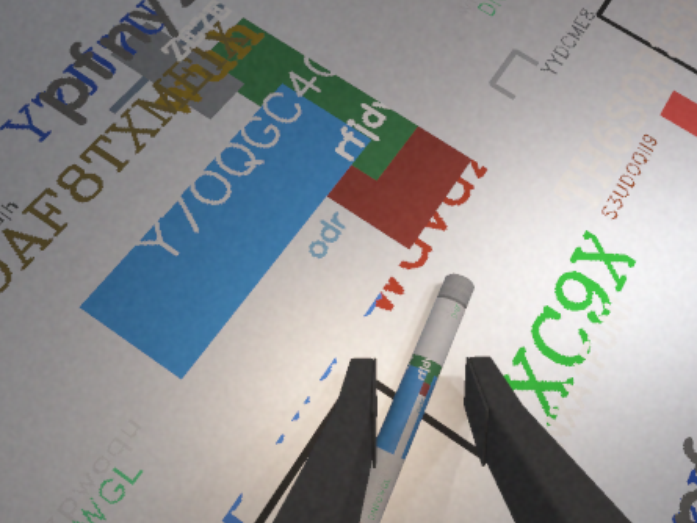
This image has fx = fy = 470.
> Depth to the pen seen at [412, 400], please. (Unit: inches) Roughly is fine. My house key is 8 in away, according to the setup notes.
5 in
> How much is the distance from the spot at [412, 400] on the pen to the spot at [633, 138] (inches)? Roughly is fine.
5 in
